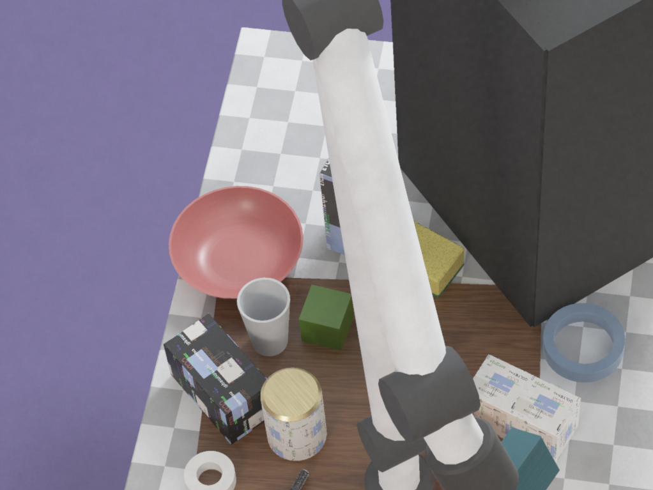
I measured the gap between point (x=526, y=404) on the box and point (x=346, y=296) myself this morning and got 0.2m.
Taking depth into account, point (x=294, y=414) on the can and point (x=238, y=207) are 0.27m apart.
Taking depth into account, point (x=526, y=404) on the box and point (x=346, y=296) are 0.2m apart.
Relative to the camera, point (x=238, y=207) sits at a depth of 1.94m.
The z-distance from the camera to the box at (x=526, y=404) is 1.76m.
